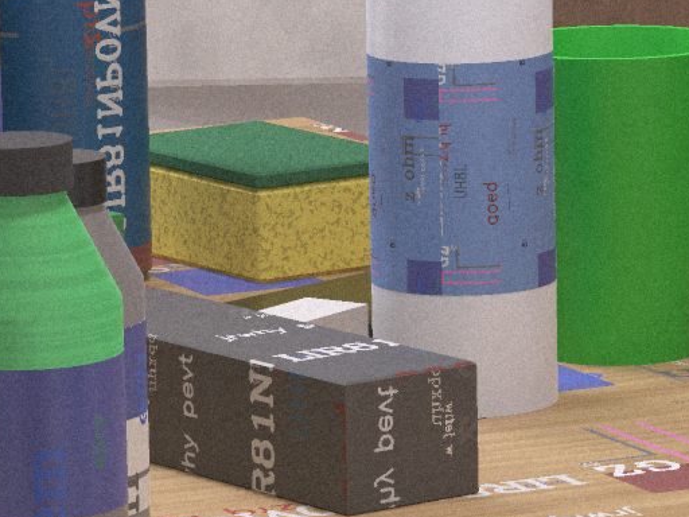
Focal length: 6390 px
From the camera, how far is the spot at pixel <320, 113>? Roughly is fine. 4.4 meters
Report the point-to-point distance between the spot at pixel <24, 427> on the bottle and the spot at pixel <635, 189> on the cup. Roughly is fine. 0.5 meters
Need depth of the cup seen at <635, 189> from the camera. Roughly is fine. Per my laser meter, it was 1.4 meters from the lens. 1.4 meters
